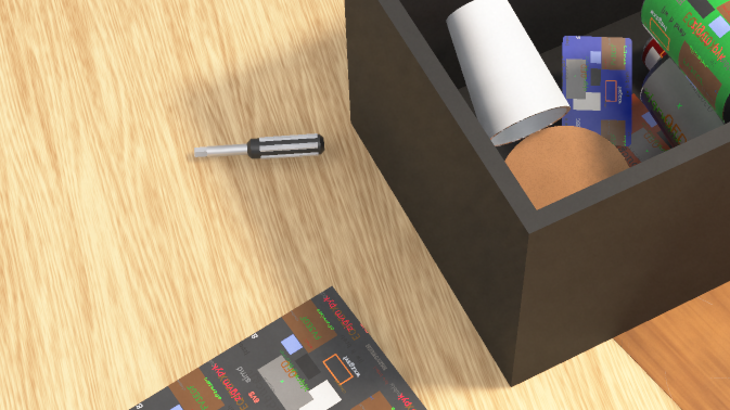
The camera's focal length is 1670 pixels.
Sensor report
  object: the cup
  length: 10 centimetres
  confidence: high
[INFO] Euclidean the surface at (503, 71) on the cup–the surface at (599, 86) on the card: 13 centimetres
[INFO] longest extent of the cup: 10 centimetres
